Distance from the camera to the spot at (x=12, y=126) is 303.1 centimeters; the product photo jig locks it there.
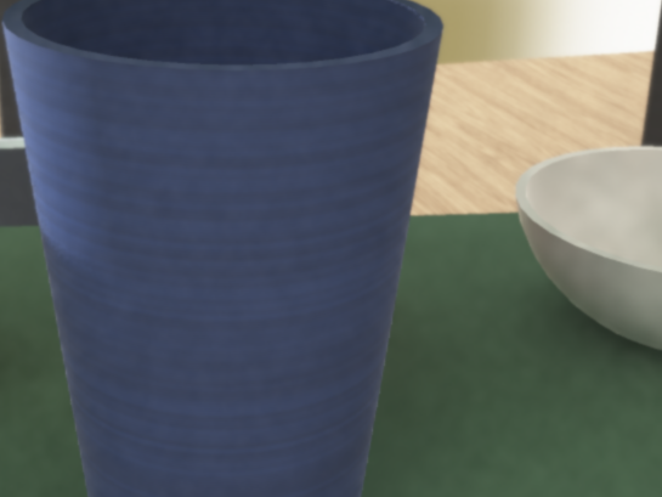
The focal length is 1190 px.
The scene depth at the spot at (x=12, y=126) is 303.1 centimeters.
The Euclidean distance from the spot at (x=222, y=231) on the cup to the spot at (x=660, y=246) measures 22.7 centimeters.
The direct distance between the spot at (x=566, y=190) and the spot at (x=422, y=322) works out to 6.7 centimeters.
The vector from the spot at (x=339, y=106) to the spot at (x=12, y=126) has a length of 298.2 centimeters.
